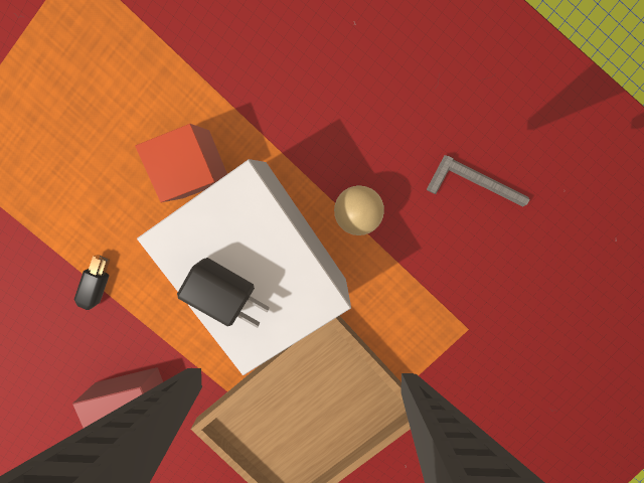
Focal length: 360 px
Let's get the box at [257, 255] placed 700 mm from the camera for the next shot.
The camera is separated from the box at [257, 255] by 245 mm.
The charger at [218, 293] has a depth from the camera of 223 mm.
